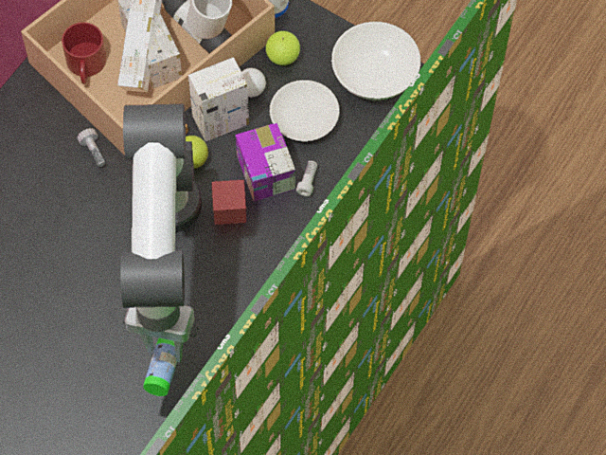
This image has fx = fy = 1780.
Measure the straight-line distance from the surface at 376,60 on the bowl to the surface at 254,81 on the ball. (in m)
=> 0.26 metres
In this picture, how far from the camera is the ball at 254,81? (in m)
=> 3.52 metres
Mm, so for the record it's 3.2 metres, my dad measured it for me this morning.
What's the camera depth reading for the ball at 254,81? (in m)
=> 3.2 metres
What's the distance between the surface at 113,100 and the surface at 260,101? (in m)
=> 0.27 metres
